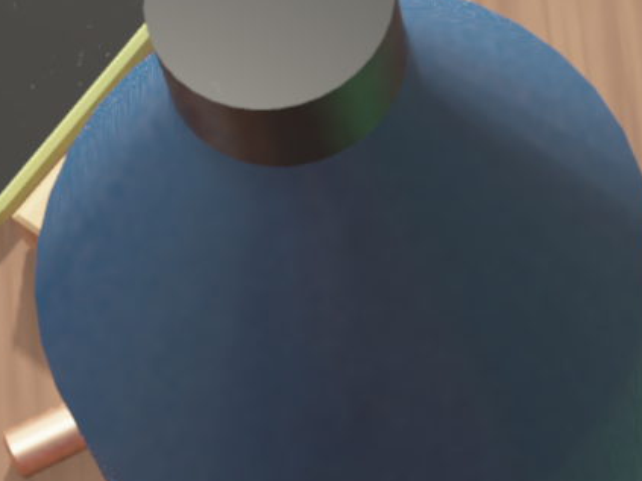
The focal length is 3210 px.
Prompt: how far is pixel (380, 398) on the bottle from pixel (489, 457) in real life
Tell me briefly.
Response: About 0.021 meters.

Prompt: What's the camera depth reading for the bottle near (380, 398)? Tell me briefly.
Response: Roughly 0.417 meters from the viewpoint.

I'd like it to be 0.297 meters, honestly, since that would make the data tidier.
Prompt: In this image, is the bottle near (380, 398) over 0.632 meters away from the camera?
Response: No.

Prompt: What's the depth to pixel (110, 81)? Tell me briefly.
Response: 0.723 meters or so.

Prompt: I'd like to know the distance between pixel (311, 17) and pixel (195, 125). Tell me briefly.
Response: ~0.021 meters

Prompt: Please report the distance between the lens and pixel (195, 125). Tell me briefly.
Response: 0.388 meters.

